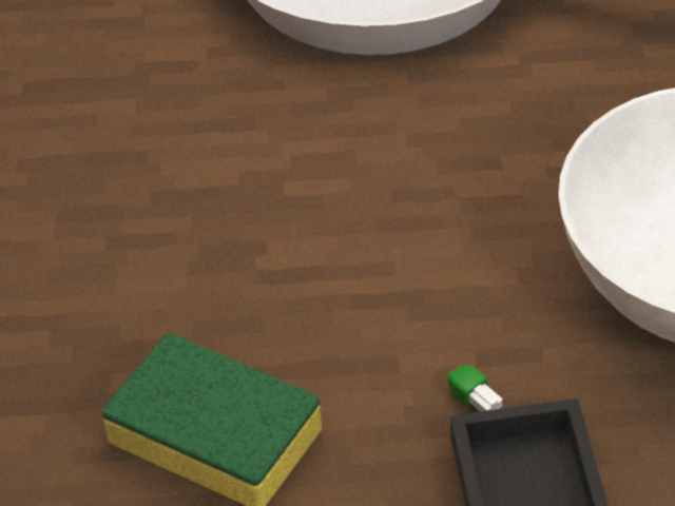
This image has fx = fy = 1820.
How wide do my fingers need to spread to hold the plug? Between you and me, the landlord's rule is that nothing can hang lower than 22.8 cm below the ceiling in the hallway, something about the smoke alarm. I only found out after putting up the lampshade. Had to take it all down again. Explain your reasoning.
Depth: about 102.0 cm
Endpoints: (462, 404), (486, 377)
Size in the image = sqrt((486 - 462)^2 + (404 - 377)^2) = 36 px
Real size = depth * size in the image / focal length = 102.0 * 36 / 1820 = 2.0 cm
